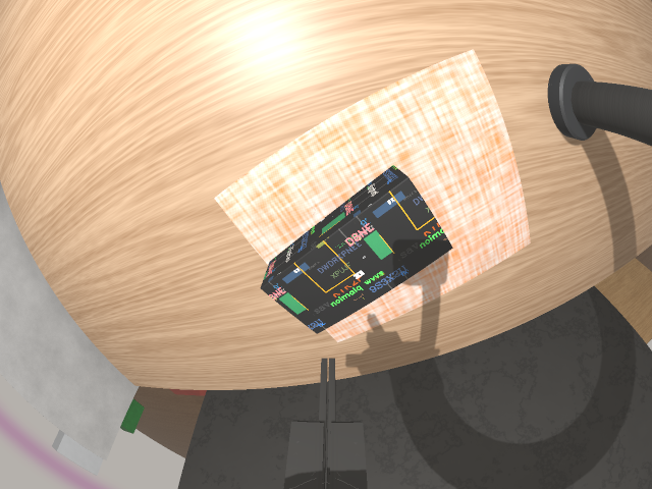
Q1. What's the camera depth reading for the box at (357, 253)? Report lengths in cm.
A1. The camera is 20.6 cm from the box at (357, 253).

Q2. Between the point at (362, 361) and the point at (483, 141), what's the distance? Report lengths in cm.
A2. About 32.5 cm, straight-line.

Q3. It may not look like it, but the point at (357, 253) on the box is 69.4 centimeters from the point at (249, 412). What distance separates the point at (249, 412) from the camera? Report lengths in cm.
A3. Depth: 62.7 cm.

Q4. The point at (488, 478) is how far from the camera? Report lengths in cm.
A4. Depth: 29.1 cm.

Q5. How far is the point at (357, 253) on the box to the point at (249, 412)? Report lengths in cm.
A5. It comes to 69.4 cm.

